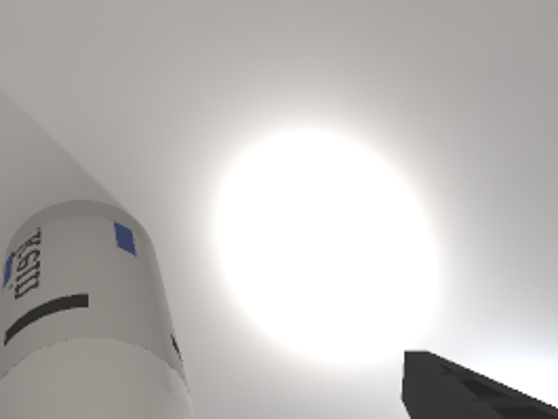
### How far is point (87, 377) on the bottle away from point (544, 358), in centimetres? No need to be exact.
Approx. 25 cm.

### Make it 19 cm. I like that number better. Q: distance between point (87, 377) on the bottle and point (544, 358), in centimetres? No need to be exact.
Approx. 25 cm.

